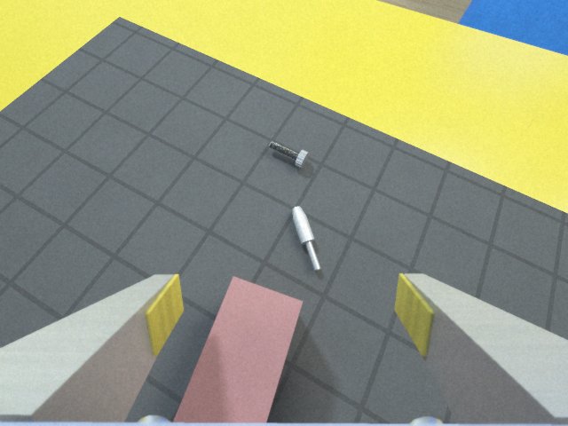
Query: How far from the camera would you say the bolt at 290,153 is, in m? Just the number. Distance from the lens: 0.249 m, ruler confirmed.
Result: 0.249
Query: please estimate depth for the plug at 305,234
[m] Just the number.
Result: 0.218
